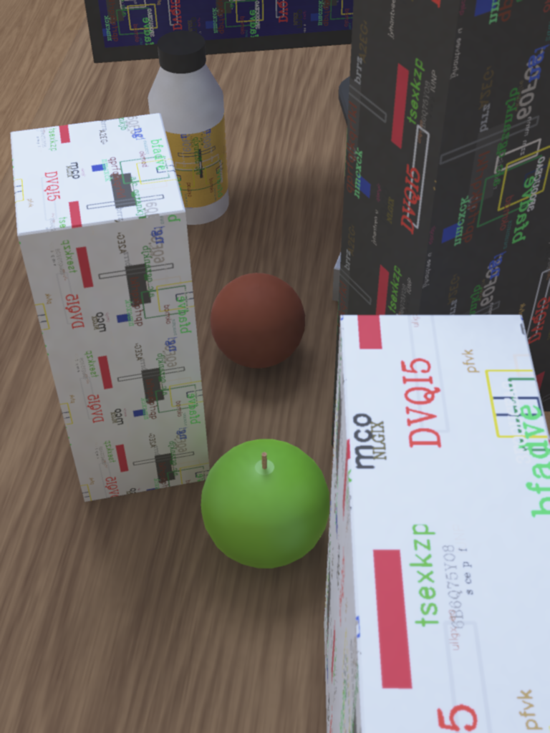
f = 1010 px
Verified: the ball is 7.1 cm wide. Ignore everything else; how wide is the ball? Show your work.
Actual span ~ 7.1 cm, as given
So the width is 7.1 cm.
